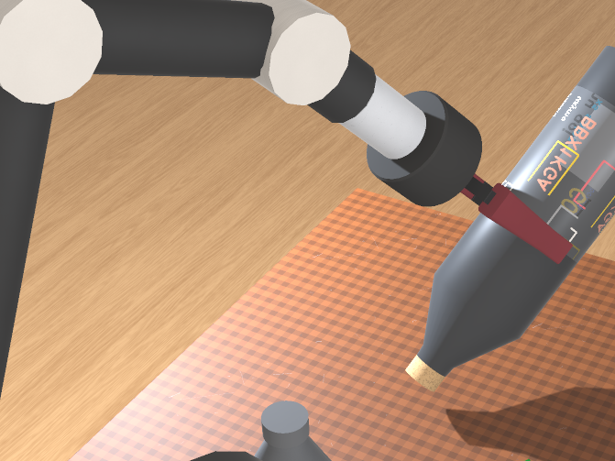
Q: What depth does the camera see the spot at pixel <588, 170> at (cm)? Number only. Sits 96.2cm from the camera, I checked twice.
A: 96.2
